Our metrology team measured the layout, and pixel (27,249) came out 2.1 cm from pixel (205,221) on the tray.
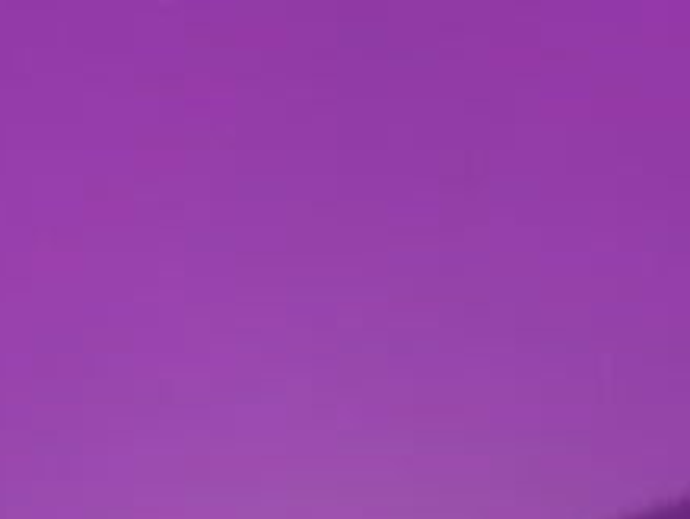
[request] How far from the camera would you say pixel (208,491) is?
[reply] 22.9 cm
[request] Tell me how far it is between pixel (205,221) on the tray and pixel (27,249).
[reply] 2.1 cm
